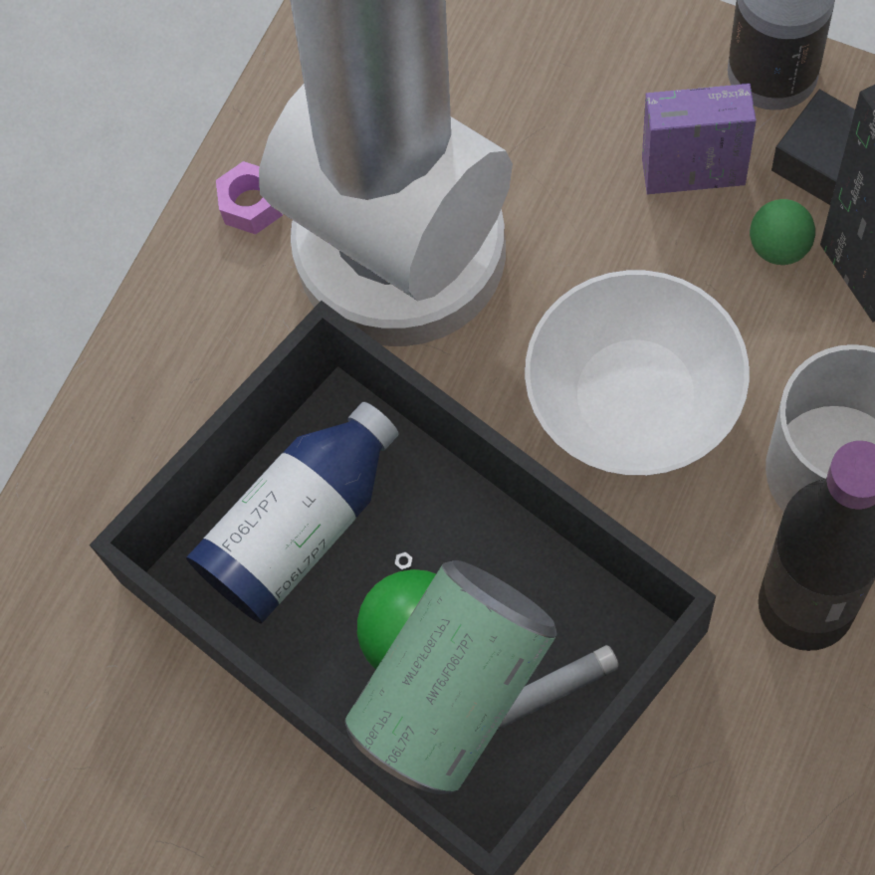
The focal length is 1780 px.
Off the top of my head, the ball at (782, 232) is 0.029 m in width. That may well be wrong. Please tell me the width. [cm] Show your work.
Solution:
Distance ≈ 114.3 cm
Opposite edges: (750, 231), (814, 231)
Apparent span = 814 - 750 = 64 px
True span = distance · apparent span / focal length = 114.3 · 64 / 1780 = 4.1 cm
